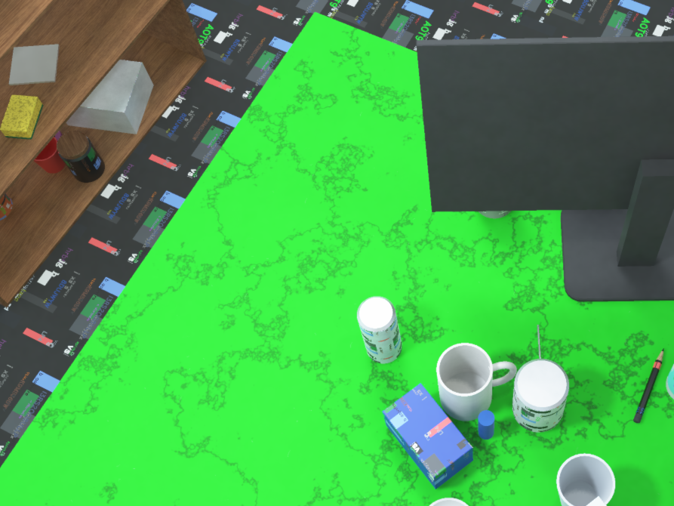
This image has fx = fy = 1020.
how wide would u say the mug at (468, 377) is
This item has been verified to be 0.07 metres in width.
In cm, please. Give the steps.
Physical span = 7.0 cm, as given
There's nothing to calculate: the width is 7.0 cm.
